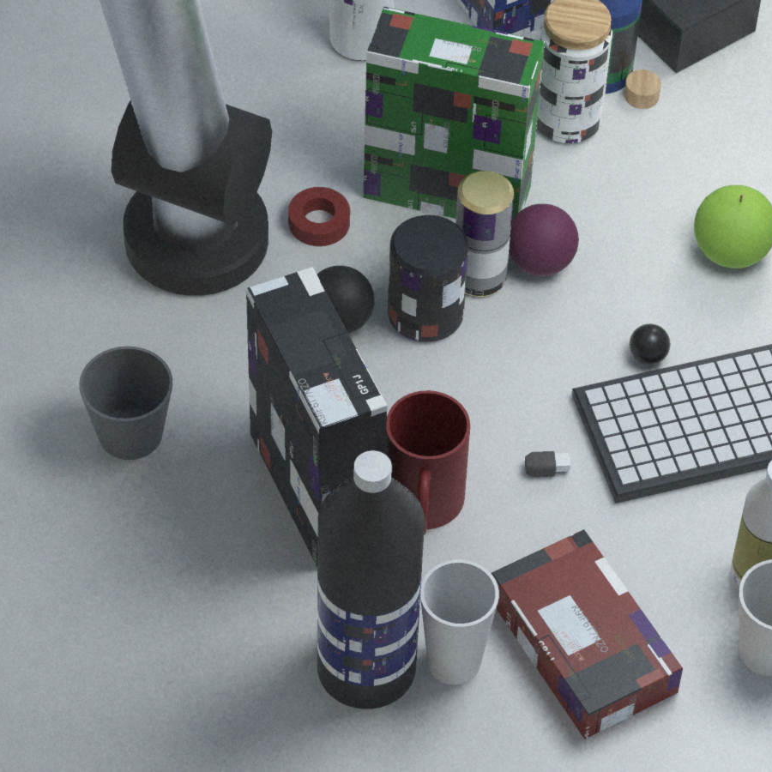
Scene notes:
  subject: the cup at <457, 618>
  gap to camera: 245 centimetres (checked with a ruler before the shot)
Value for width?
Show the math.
Distance ~ 245.0 cm (given)
Edge pixels: (423, 622), (491, 622)
Size in pixels = 491 - 423 = 68 px
Focal length ~ 2860 px
Physical size = distance * size in pixels / focal length = 245.0 * 68 / 2860 = 5.8 cm
